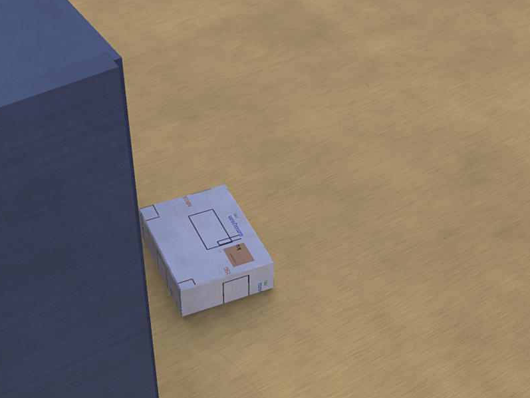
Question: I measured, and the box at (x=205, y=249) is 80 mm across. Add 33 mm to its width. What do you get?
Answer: That would be 113 mm.

